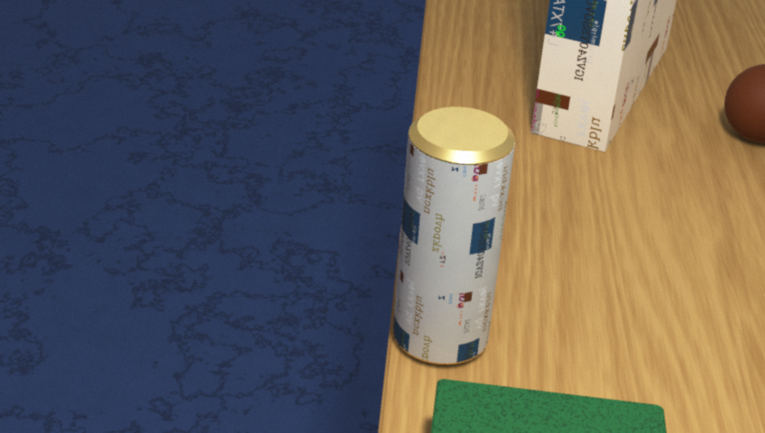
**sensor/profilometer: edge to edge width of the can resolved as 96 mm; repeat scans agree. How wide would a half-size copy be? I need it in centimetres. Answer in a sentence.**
That comes to 4.8 cm.

